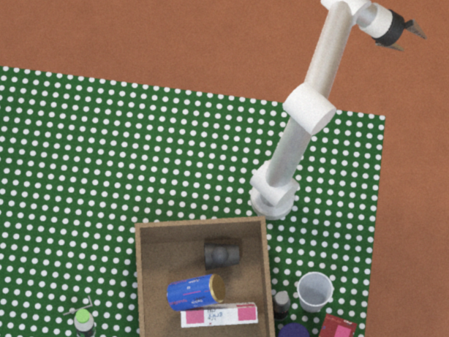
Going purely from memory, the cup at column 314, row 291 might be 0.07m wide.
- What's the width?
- about 0.09m
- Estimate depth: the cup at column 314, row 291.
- about 3.39m
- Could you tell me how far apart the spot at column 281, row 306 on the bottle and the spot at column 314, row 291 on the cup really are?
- about 0.14m
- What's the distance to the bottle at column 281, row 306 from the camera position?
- about 3.27m
